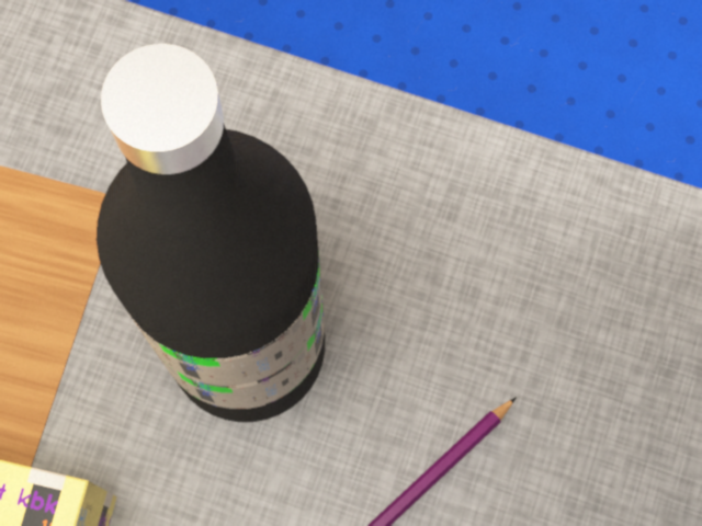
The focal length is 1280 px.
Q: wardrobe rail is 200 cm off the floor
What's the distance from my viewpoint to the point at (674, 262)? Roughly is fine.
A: 63 cm
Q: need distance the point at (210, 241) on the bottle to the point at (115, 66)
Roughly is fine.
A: 8 cm
